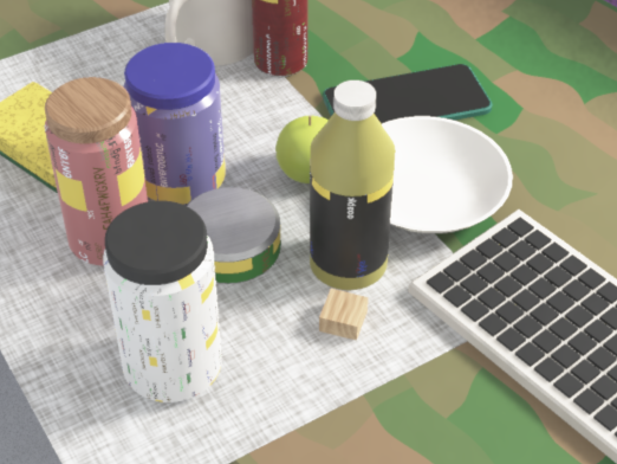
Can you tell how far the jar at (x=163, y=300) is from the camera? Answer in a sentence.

It's 0.784 m away.

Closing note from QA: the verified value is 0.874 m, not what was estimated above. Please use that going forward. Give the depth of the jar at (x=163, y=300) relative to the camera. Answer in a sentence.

The camera is 0.874 m from the jar at (x=163, y=300).

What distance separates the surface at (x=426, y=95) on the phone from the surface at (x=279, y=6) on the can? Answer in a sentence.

I get 0.181 m.

